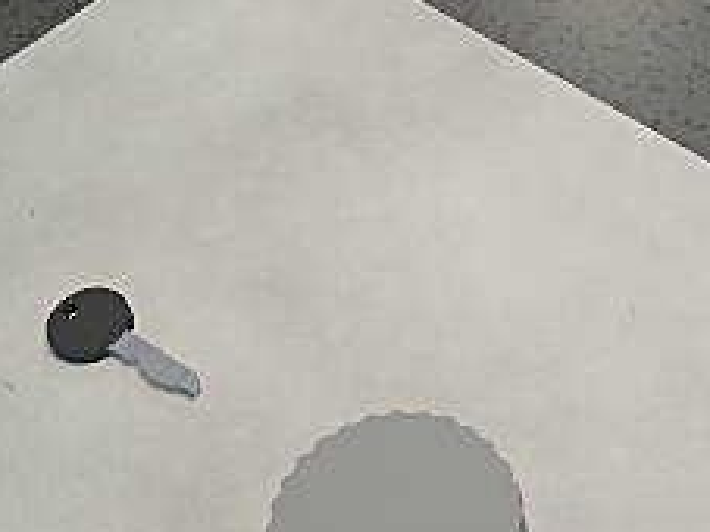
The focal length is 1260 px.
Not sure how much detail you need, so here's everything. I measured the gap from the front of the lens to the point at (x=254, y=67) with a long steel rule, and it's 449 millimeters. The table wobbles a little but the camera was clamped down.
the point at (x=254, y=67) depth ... 449 millimeters
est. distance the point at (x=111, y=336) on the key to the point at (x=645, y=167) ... 170 millimeters
